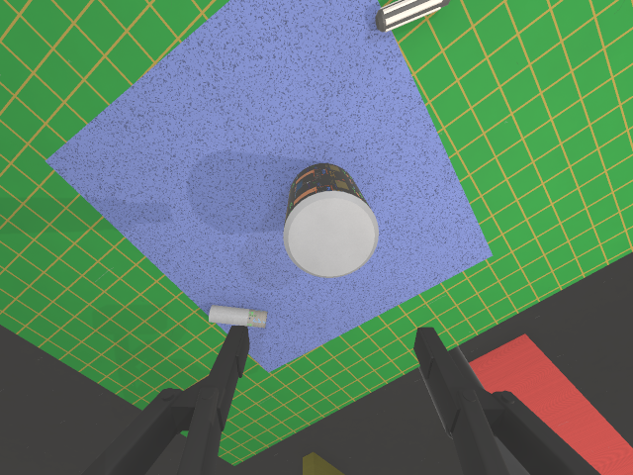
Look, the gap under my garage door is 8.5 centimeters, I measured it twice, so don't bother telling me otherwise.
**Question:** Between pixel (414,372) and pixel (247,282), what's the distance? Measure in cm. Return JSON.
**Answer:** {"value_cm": 153.1}

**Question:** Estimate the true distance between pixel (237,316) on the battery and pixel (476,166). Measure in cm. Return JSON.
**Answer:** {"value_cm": 32.3}

